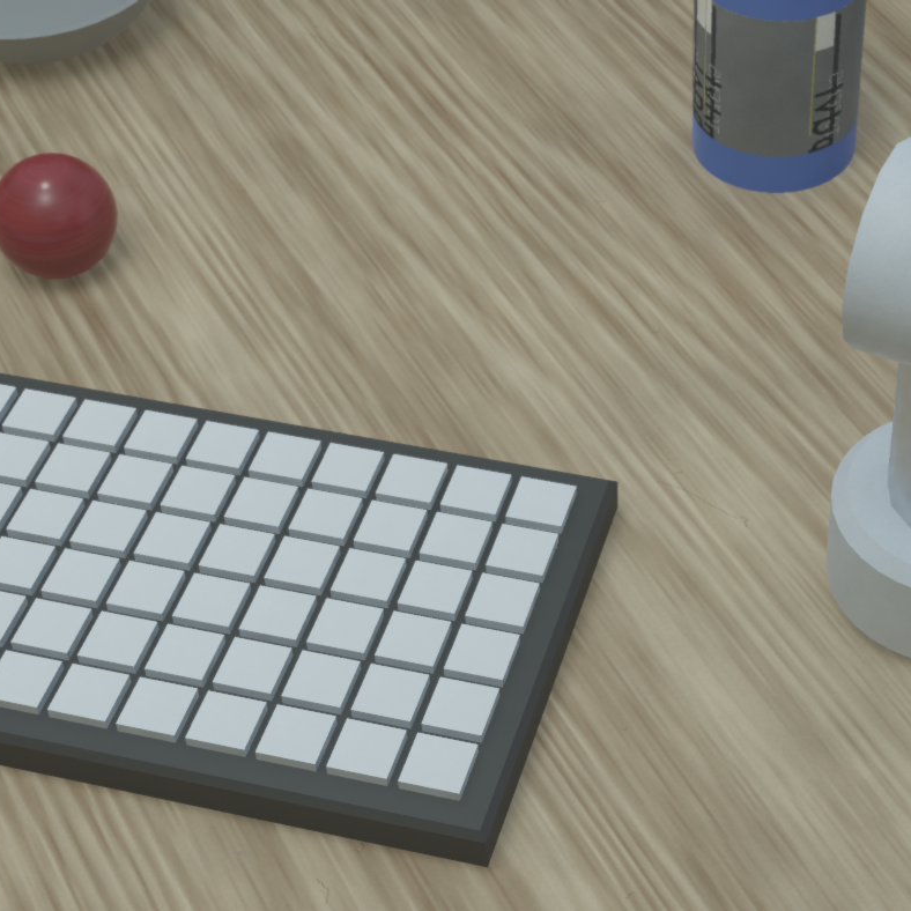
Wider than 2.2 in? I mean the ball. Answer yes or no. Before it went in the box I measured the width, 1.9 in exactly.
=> no
